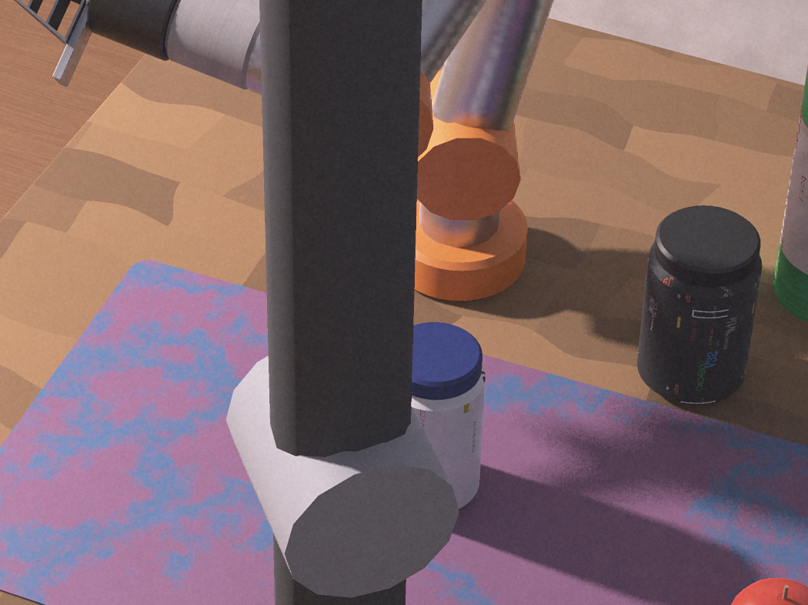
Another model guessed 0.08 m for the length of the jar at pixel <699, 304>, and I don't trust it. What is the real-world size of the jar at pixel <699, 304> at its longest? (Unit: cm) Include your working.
Distance ≈ 162.4 cm
Endpoints: (687, 403), (712, 206)
Apparent size = sqrt((712 - 687)^2 + (403 - 206)^2) = 199 px
Focal length ≈ 2550 px
Real size = distance * apparent size / focal length = 162.4 * 199 / 2550 = 12.7 cm
